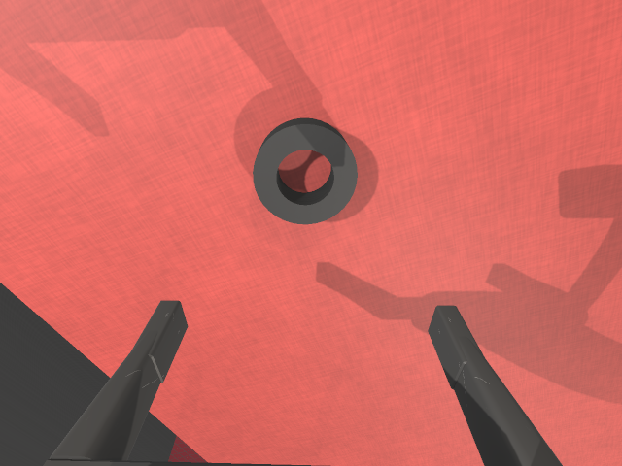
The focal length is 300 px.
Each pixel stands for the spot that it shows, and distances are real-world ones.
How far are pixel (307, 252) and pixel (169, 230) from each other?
about 0.095 m
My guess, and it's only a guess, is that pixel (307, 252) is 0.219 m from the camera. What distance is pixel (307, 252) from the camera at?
about 0.213 m
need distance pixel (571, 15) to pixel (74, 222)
about 0.304 m
